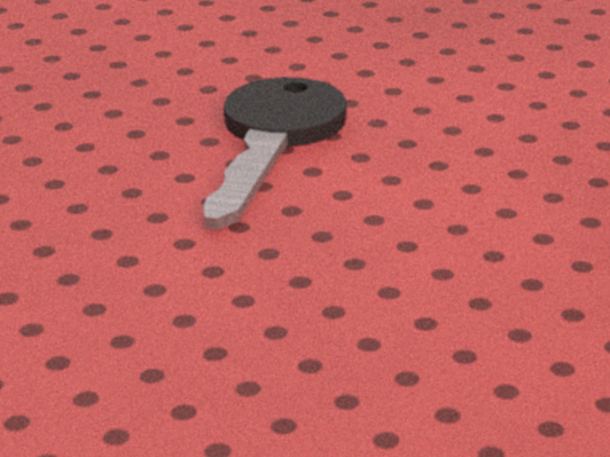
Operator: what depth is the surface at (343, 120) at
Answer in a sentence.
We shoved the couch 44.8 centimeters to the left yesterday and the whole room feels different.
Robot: Along the camera's viewing axis, the surface at (343, 120) is 24.5 centimeters out.
